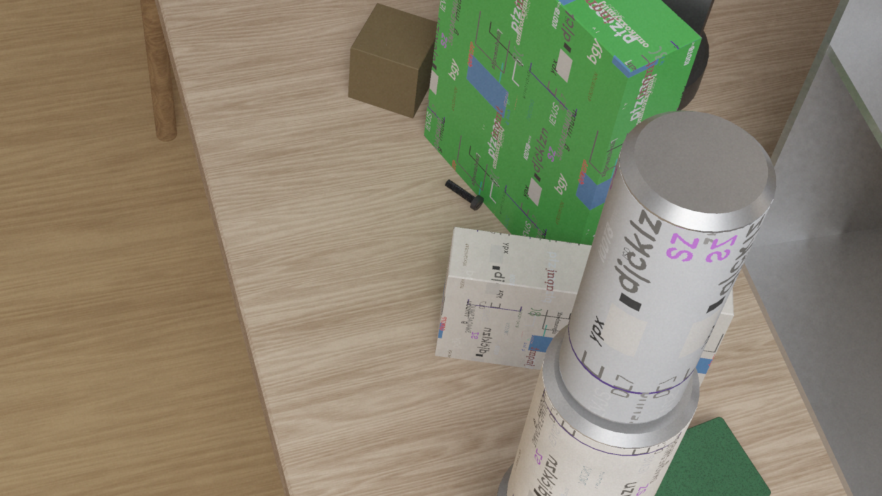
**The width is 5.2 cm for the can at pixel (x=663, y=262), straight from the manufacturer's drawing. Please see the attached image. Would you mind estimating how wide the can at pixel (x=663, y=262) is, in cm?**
5.2 cm wide.

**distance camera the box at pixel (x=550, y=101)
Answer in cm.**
82.6 cm from the camera.

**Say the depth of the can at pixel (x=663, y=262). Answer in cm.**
The camera is 44.5 cm from the can at pixel (x=663, y=262).

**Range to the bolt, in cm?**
The camera is 95.4 cm from the bolt.

